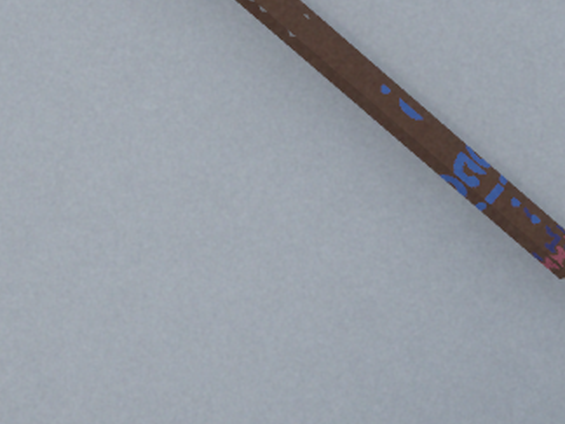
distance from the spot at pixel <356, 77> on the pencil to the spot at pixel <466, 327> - 5 cm
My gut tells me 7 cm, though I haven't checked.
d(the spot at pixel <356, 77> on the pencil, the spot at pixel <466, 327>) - 5 cm
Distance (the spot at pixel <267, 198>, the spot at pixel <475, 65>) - 5 cm
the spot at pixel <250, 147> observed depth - 19 cm
